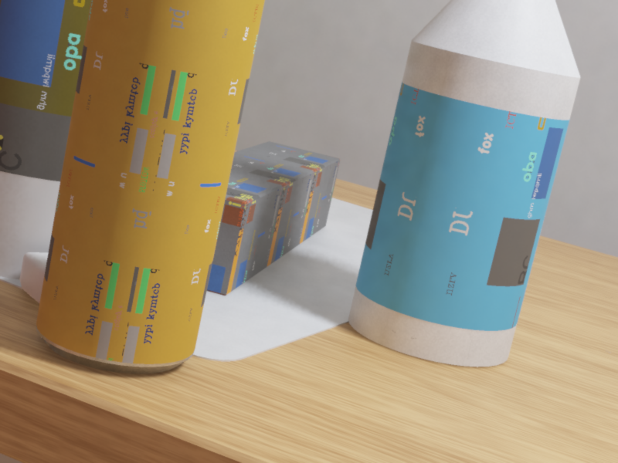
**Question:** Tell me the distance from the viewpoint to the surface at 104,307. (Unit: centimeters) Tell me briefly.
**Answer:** 36.7 cm.

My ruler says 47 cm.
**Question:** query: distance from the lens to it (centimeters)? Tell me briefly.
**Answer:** 47 cm, as you mentioned.

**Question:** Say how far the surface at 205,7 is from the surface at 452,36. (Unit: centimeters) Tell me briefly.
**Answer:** 16.5 cm

